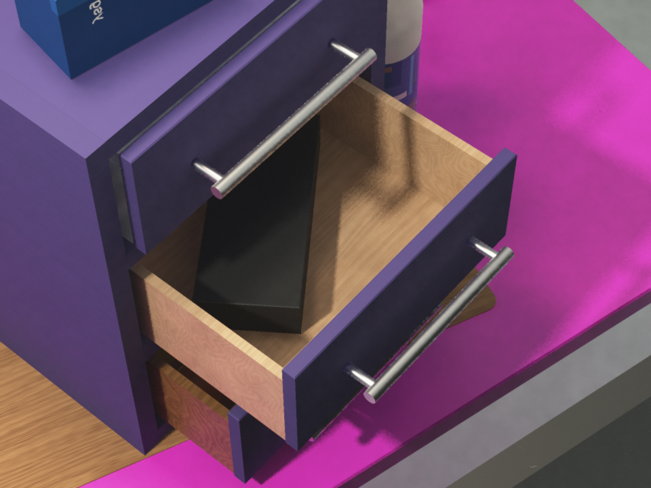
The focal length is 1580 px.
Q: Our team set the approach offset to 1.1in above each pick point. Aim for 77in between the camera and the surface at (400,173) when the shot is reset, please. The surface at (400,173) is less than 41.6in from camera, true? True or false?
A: False.
